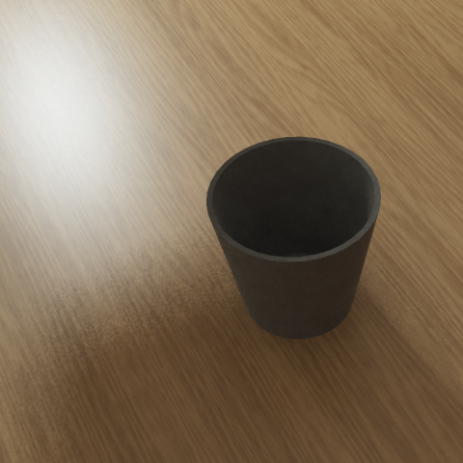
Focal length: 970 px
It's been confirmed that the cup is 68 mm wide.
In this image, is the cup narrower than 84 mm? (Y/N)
Y
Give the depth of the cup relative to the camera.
458 mm
